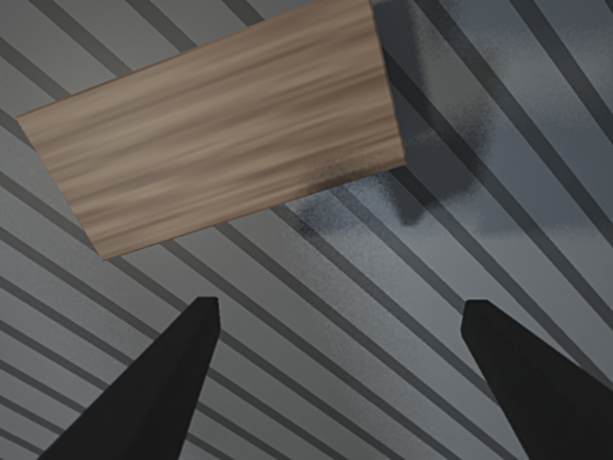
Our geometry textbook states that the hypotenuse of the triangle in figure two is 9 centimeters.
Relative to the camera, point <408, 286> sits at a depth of 17 centimeters.
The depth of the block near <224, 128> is 10 centimeters.
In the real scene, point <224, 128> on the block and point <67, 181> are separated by 5 centimeters, point to point.
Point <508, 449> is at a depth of 21 centimeters.
